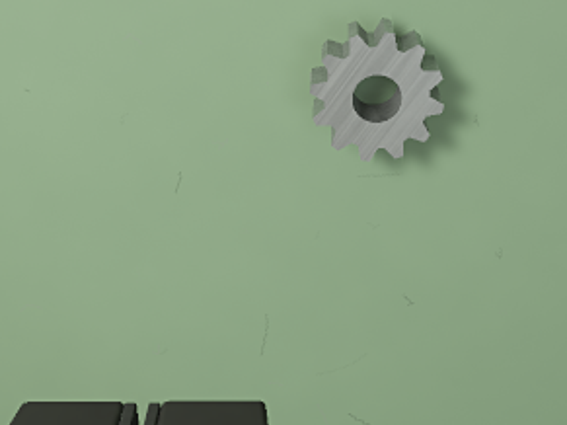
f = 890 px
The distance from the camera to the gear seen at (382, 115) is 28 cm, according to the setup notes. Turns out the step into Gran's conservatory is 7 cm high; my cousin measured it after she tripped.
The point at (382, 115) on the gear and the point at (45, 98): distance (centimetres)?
11
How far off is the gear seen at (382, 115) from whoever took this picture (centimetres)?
28
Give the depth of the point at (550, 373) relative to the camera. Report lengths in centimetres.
33.5
